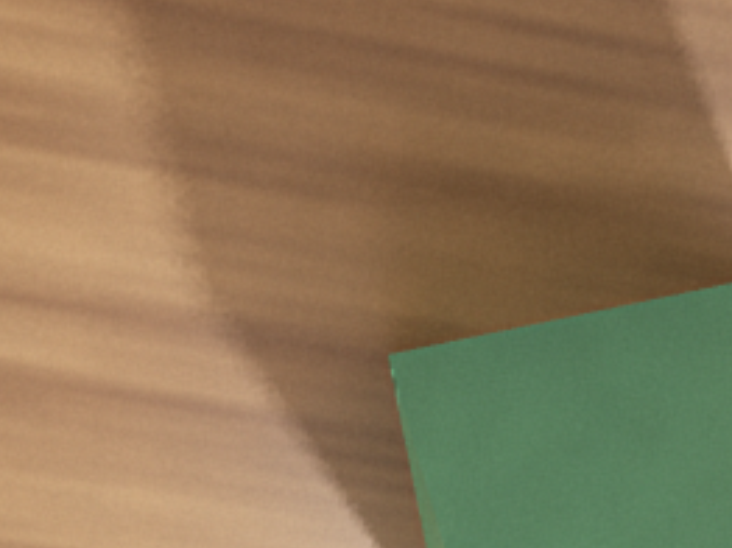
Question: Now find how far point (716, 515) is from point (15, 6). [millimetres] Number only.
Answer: 83

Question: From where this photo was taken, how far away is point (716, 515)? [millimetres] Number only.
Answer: 127

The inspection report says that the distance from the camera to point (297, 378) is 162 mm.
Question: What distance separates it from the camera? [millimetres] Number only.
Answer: 162

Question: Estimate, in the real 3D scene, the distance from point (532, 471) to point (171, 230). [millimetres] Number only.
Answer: 47

